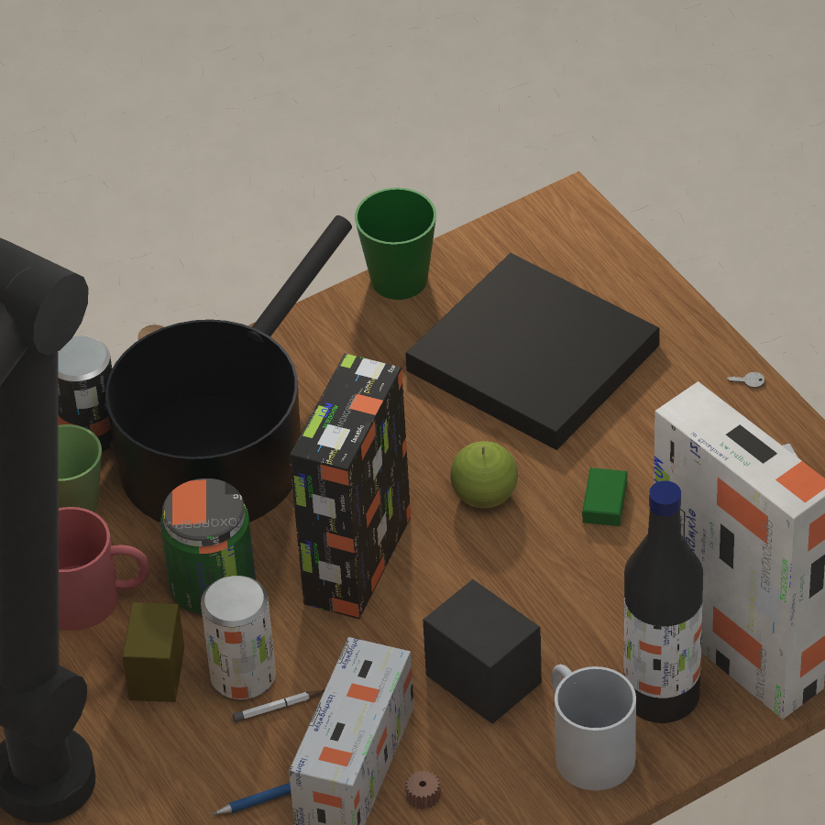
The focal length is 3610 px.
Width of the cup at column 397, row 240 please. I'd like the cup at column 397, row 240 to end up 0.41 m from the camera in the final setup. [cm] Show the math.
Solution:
Distance: about 393.5 cm
Edges: (361, 243), (432, 243)
Span in the image = 432 - 361 = 71 px
True span = distance * span in the image / focal length = 393.5 * 71 / 3610 = 7.7 cm
